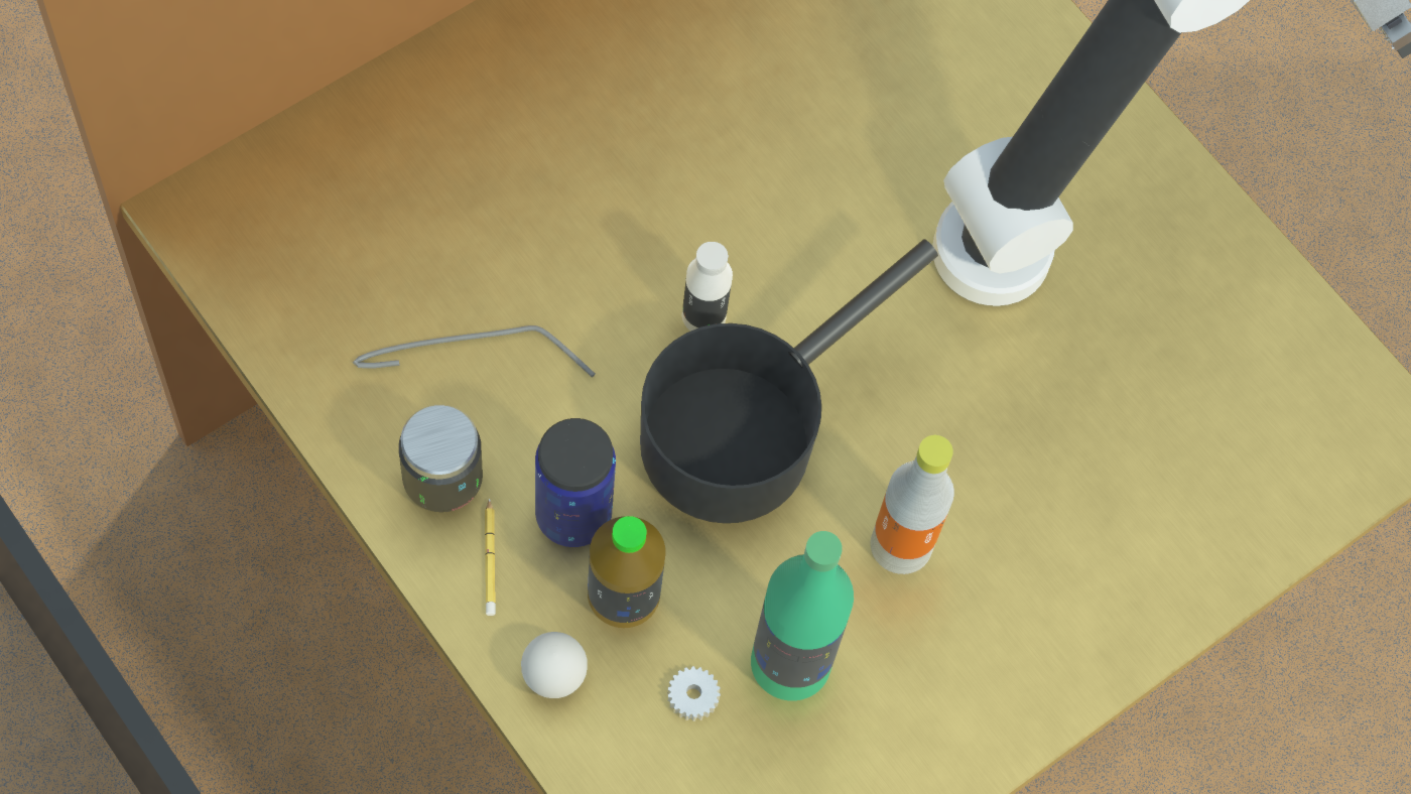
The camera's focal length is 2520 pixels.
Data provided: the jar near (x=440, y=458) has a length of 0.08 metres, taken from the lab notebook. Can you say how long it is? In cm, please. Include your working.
True span ≈ 8.0 cm (given)
There's nothing to calculate: the length is 8.0 cm.
